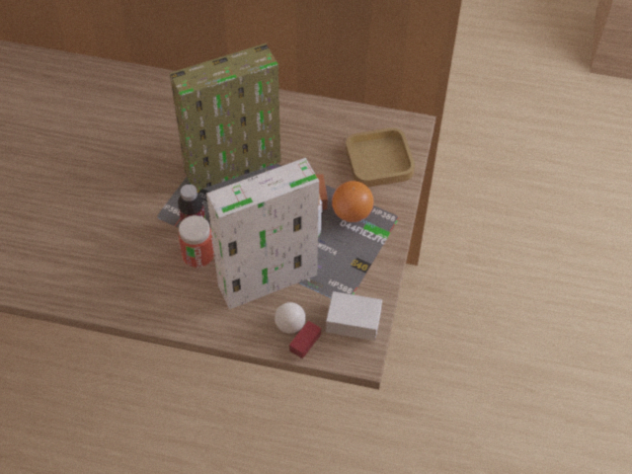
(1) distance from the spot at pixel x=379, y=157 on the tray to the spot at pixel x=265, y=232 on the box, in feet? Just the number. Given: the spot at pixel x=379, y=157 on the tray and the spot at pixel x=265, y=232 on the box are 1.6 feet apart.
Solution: 1.6
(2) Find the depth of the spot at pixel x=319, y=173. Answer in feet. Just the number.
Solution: 7.8
